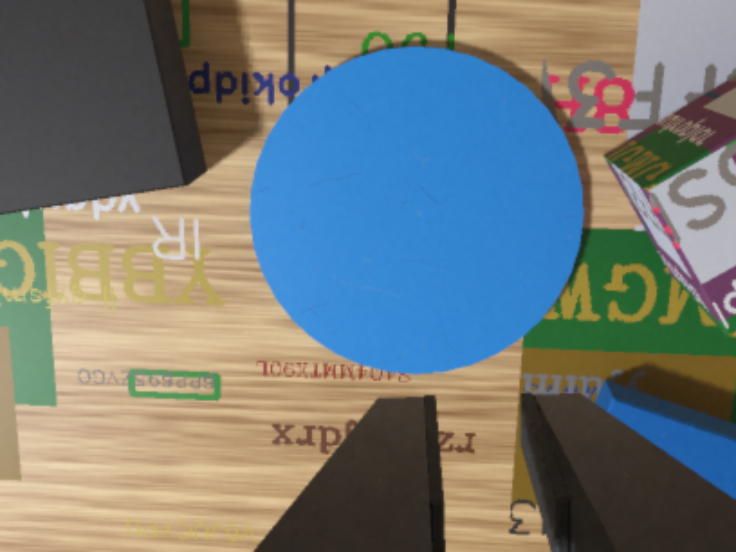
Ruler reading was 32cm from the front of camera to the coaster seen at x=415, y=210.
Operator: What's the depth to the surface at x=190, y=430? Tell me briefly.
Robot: The camera sees the surface at x=190, y=430 at a depth of 35.2cm.
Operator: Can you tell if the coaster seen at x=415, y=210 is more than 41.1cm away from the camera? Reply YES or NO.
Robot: NO
